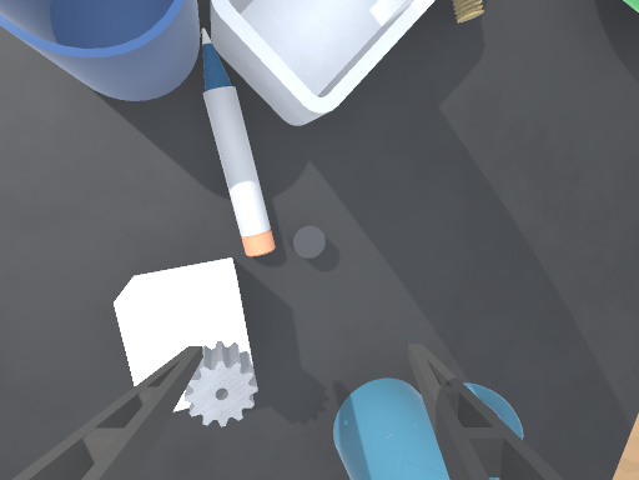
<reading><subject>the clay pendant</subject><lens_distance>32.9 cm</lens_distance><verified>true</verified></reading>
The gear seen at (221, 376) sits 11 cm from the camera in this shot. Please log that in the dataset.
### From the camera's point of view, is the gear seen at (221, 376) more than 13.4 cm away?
No.

